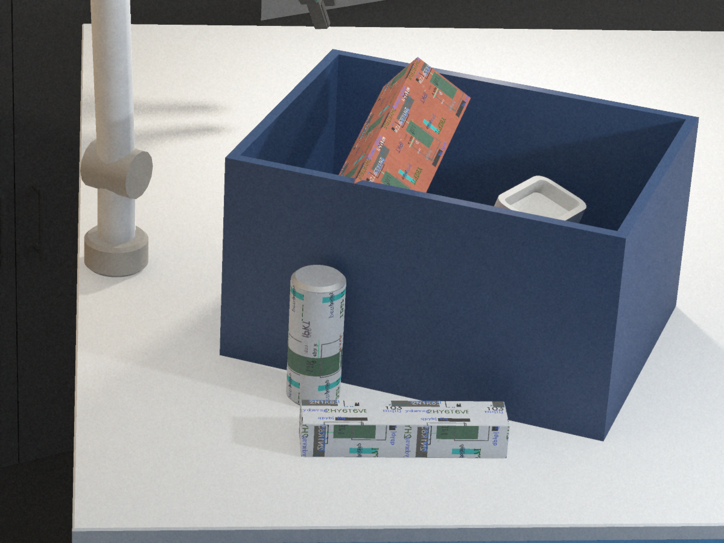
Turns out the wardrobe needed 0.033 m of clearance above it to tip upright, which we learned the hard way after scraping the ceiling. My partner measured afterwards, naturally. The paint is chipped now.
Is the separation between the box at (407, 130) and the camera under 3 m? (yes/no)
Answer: yes
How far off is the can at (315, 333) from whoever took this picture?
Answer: 2.43 m
